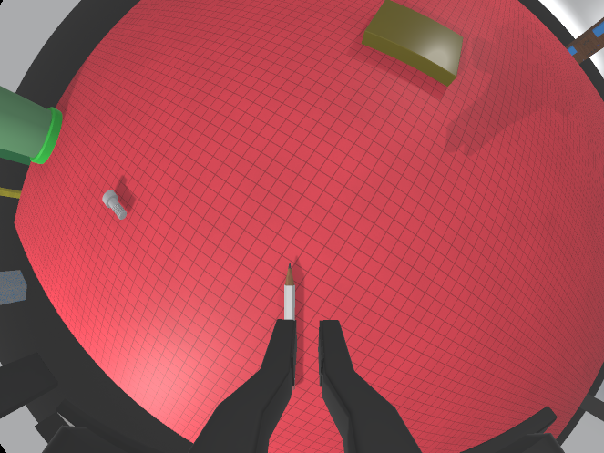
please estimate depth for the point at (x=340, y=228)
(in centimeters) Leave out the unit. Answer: 18
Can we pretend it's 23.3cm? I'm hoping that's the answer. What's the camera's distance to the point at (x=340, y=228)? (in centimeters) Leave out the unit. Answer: 18
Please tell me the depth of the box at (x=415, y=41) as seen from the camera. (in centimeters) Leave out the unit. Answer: 16.3
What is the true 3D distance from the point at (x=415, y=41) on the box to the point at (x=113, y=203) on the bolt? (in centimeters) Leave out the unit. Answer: 33.3
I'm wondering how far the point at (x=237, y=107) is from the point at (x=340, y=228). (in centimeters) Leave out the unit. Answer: 13.8
